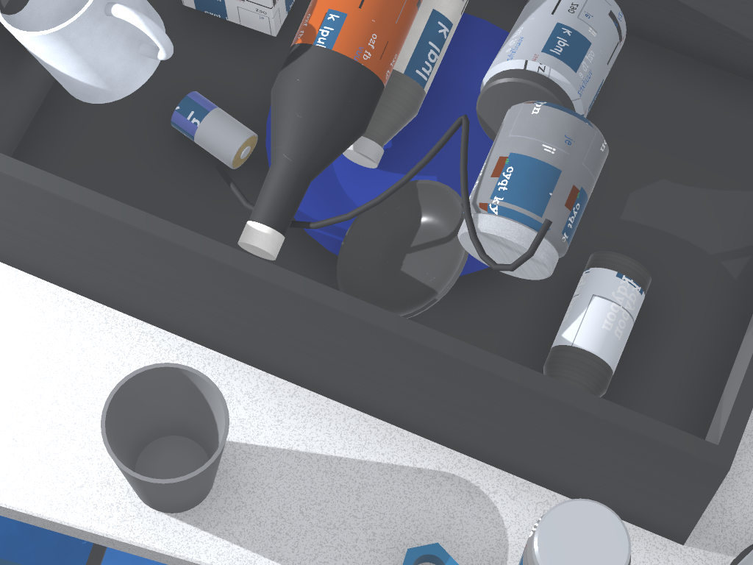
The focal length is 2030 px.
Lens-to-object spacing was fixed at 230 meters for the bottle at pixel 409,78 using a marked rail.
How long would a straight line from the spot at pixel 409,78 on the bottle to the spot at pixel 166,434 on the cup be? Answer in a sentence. That's roughly 0.33 meters.
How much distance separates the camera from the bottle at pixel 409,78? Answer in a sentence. I think there's been a mix-up: it looks like 1.55 meters, not 230 meters.
